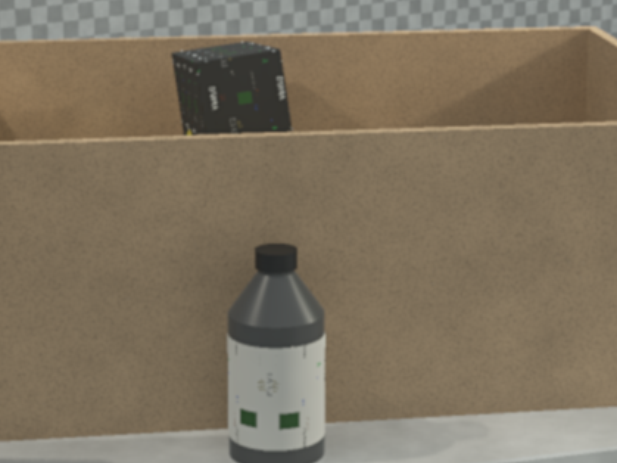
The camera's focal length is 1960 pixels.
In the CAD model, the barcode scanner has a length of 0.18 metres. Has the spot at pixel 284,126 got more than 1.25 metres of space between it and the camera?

yes

